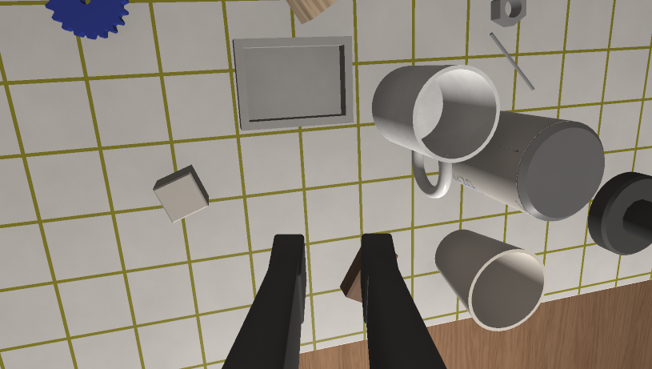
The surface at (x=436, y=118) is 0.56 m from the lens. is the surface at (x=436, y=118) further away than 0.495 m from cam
yes
